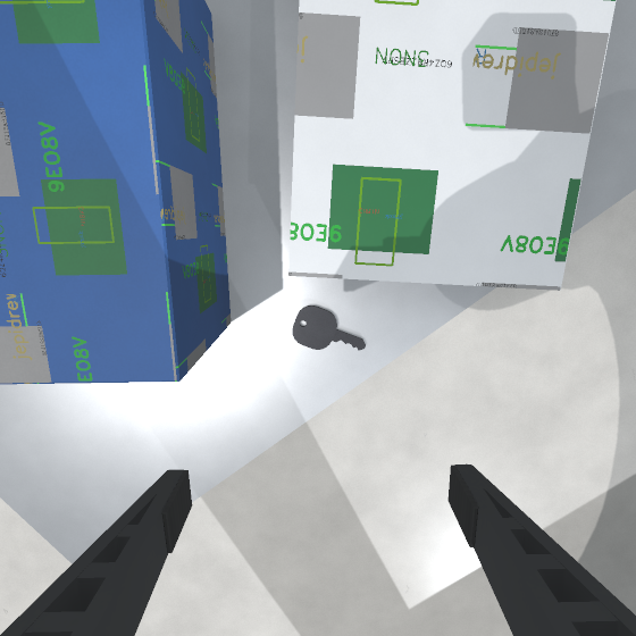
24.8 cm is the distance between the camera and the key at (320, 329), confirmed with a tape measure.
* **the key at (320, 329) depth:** 24.8 cm
